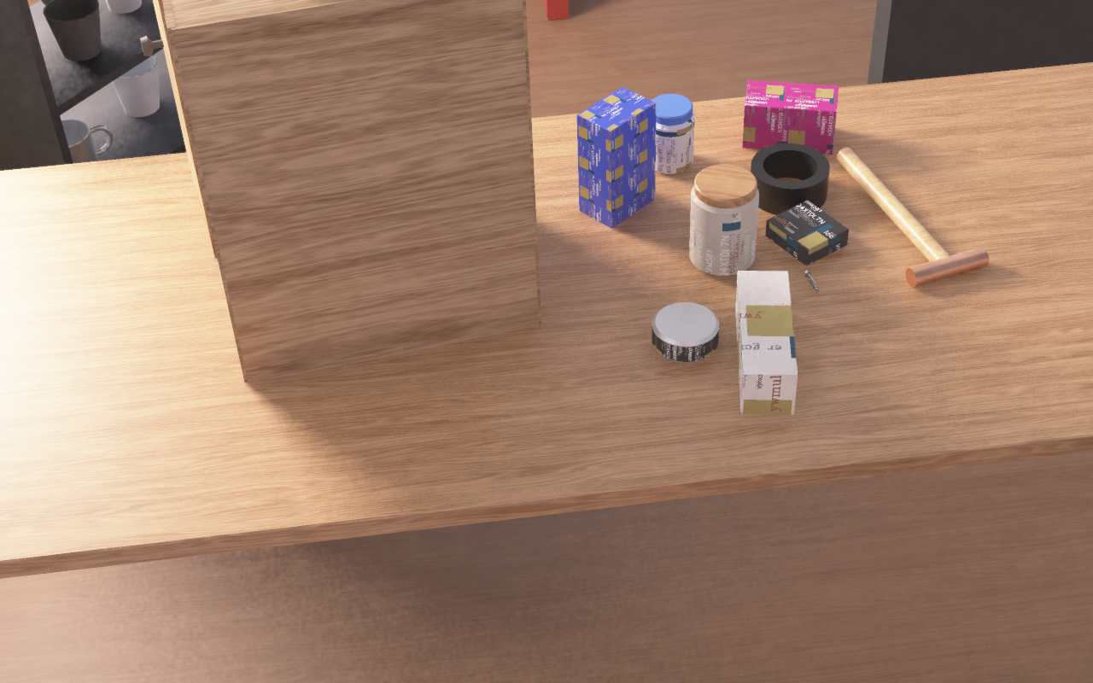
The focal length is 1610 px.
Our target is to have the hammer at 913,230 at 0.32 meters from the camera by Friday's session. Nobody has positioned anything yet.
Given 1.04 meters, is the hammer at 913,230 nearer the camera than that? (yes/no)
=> no
